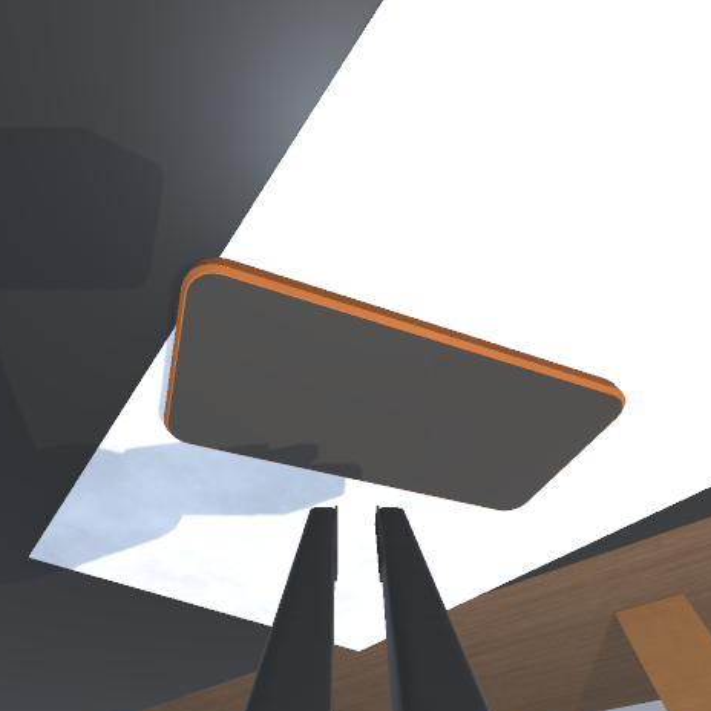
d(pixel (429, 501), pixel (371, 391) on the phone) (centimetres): 8.1
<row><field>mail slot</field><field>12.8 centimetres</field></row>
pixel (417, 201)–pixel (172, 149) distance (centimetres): 6.2
